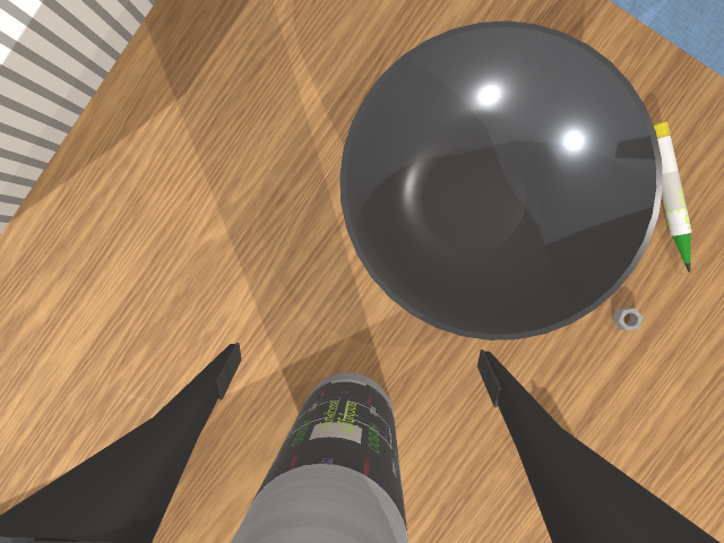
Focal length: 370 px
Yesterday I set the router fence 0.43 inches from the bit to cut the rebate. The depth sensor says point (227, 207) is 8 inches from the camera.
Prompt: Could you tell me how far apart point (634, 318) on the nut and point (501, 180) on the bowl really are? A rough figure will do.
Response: I get 4 inches.

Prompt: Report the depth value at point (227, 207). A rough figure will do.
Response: That's 8 inches.

